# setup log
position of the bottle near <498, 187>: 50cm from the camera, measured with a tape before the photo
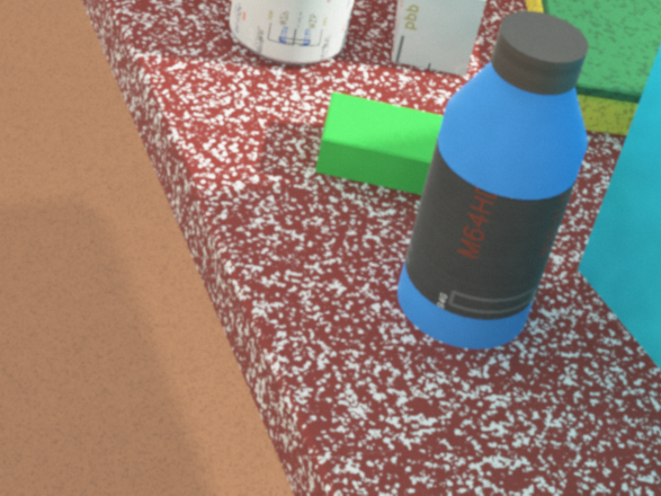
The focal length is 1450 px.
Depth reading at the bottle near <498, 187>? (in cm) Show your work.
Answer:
Depth = 50.0 cm (as stated)
Answer: 50.0 cm
